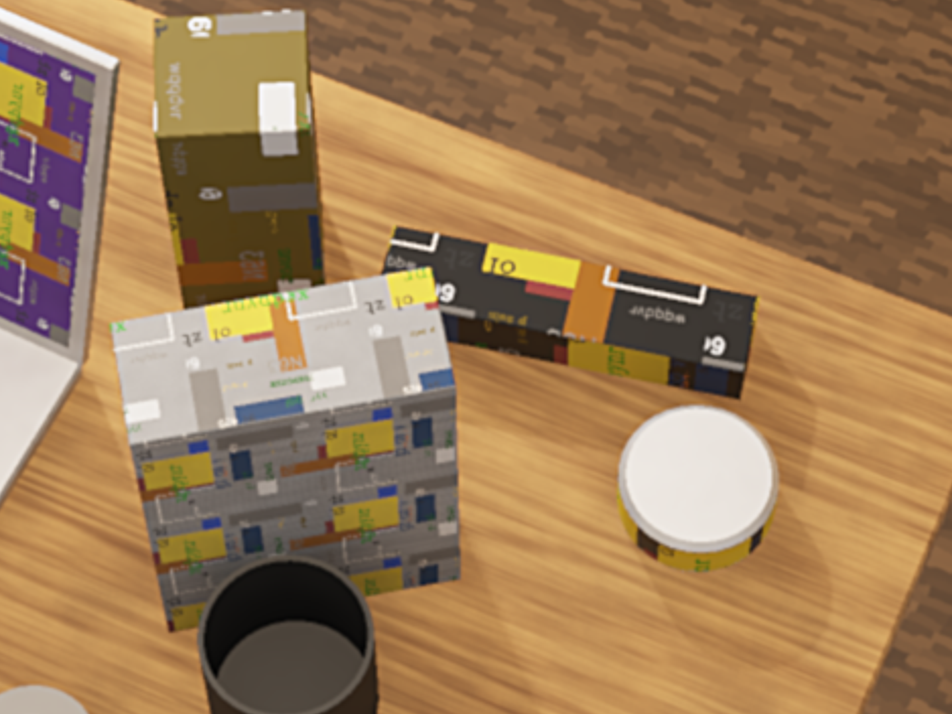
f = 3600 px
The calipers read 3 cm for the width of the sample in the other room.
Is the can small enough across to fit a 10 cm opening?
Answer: Yes
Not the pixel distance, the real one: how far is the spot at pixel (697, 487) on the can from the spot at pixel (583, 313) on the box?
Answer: 12 cm
